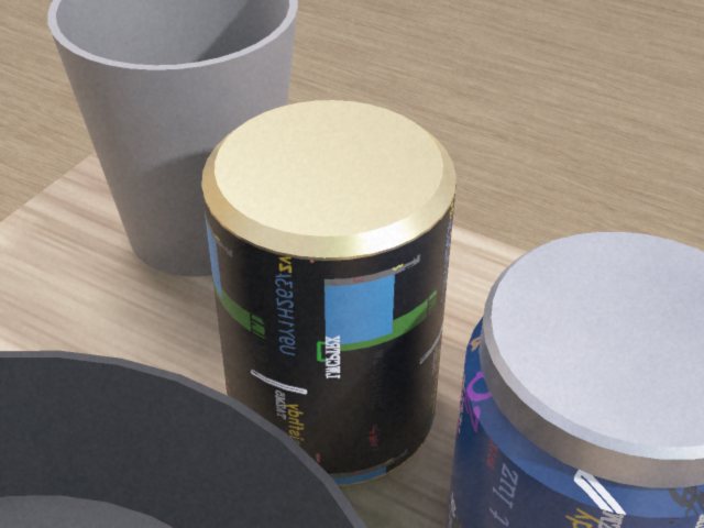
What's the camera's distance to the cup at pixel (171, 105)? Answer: 344 mm
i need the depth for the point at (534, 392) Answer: 240 mm
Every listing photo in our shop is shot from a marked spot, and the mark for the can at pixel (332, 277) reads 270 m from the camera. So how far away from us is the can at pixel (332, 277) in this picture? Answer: That 270 m doesn't fit this picture. I'd estimate 268 mm.
